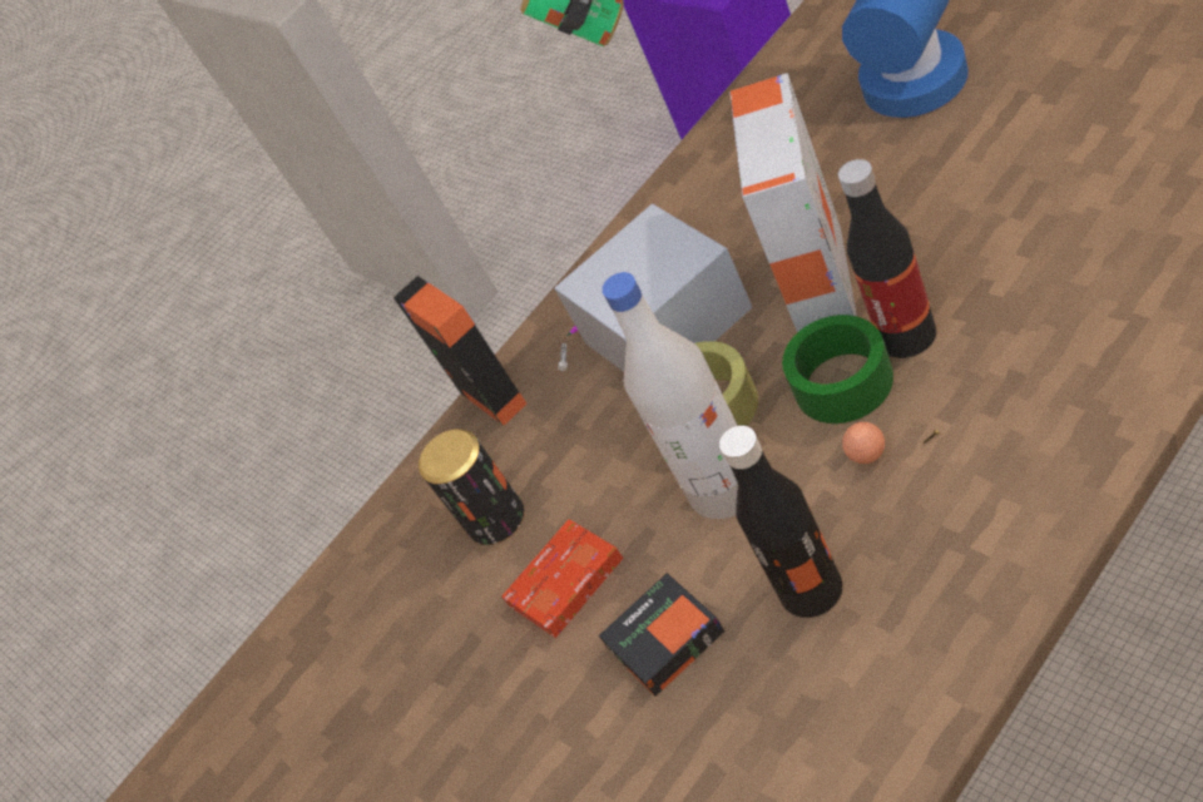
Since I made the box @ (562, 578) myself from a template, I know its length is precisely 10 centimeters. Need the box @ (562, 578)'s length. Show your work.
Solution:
Actual size: about 10.0 cm, as given
So the length is 10.0 cm.
